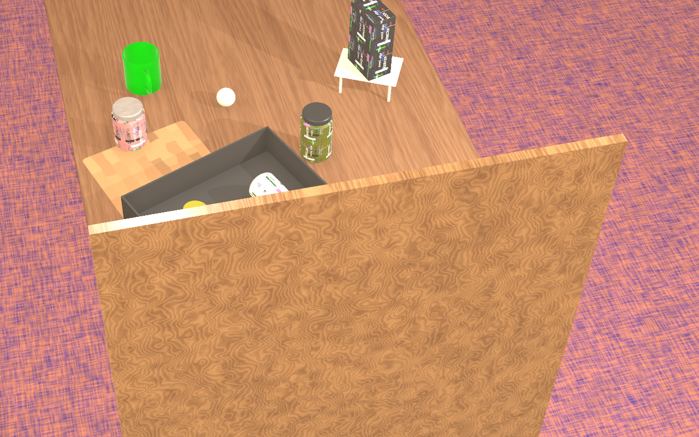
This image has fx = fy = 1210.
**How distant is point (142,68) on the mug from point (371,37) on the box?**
0.54 meters

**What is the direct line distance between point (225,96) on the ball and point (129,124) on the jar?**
0.26 meters

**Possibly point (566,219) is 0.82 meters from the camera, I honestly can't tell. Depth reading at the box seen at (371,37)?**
2.77 meters

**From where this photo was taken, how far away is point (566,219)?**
2.2 meters

